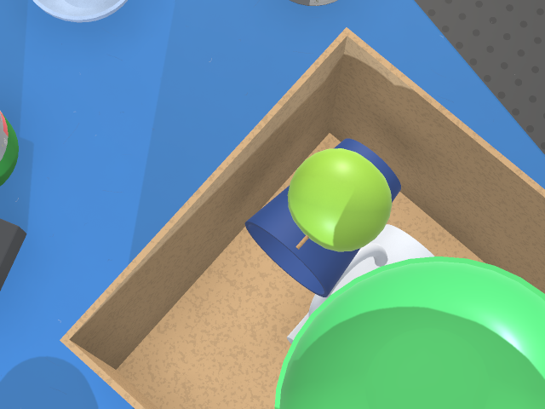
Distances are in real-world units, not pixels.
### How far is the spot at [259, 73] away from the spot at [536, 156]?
About 0.233 metres.

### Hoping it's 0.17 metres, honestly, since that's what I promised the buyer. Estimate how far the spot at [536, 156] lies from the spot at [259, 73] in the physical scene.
Estimated: 0.233 metres.

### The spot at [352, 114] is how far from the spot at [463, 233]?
About 0.131 metres.

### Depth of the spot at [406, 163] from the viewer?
The depth is 0.859 metres.

